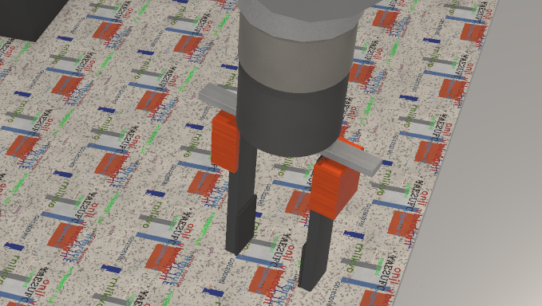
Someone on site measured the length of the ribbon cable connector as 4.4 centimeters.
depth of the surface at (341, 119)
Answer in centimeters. 67.5
